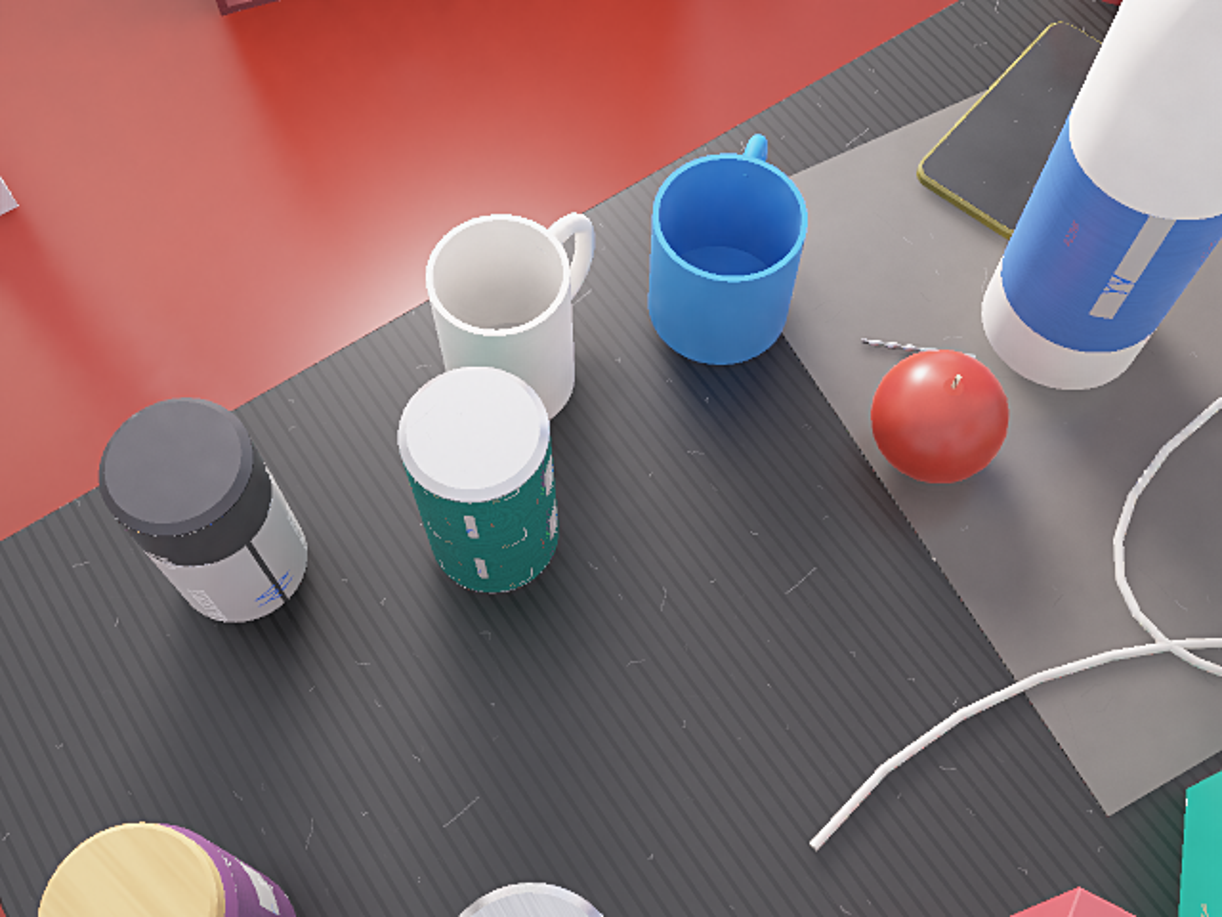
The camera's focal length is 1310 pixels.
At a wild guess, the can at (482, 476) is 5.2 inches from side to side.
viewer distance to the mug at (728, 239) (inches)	29.2
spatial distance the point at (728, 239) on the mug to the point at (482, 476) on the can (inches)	10.1
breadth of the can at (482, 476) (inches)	2.5
